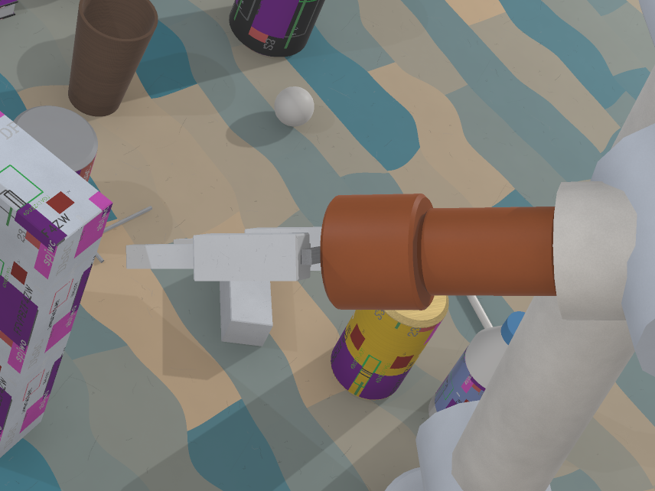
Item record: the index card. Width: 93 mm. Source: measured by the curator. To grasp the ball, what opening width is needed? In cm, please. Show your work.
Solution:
Distance from the camera ≈ 141.6 cm
Edge pixels: (274, 106), (314, 106)
Span in the image = 314 - 274 = 40 px
Focal length ≈ 1440 px
True span = distance from the camera × span in the image / focal length = 141.6 × 40 / 1440 = 3.9 cm
